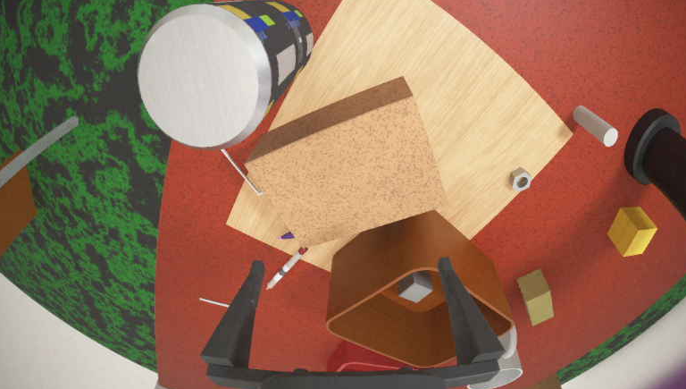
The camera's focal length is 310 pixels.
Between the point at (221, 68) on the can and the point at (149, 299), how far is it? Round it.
About 247 cm

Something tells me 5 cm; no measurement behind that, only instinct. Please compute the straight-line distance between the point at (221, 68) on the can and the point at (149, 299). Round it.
About 247 cm

